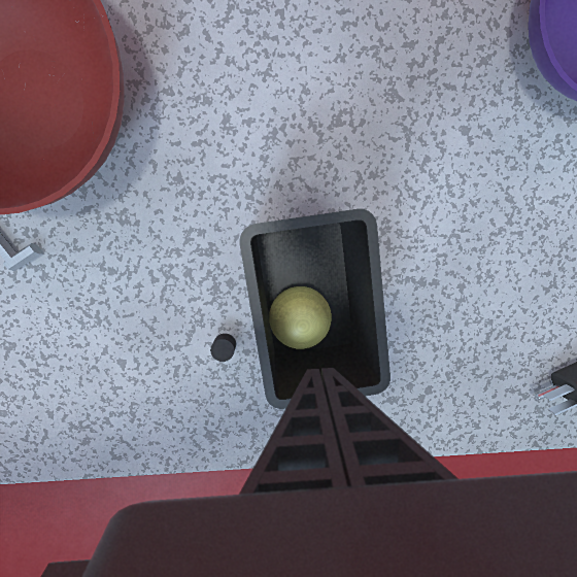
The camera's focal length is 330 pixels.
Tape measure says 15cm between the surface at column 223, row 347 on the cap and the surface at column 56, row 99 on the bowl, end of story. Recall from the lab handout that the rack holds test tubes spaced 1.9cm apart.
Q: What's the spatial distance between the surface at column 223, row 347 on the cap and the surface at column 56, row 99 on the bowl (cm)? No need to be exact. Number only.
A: 15
